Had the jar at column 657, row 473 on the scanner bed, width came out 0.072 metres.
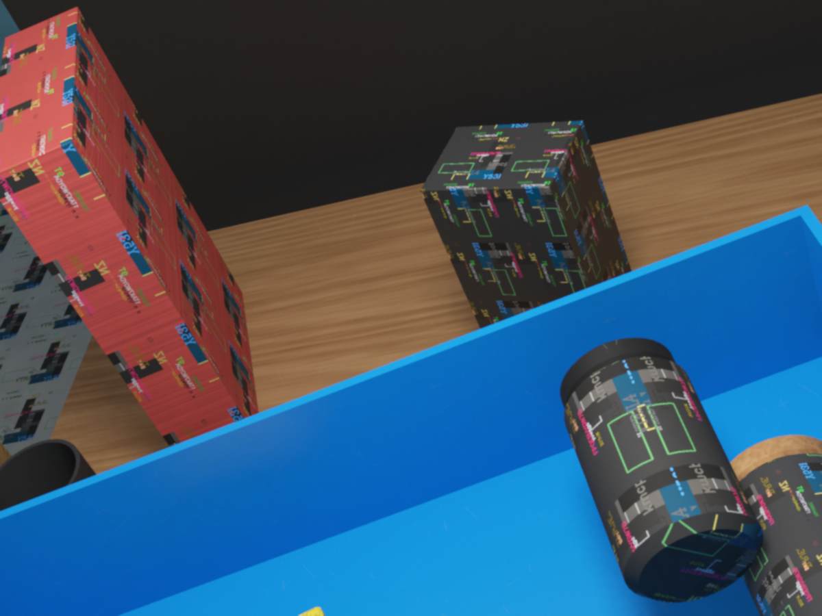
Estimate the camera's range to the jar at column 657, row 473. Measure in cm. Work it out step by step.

Real size = 7.2 cm (your figure)
Edge pixels: (594, 499), (718, 439)
Size in the image = √((718 - 594)² + (499 - 439)²) = 138 px
Focal length ≈ 1340 px
Distance from the camera = focal length · real size / size in the image = 1340 · 7.2 / 138 = 69.9 cm
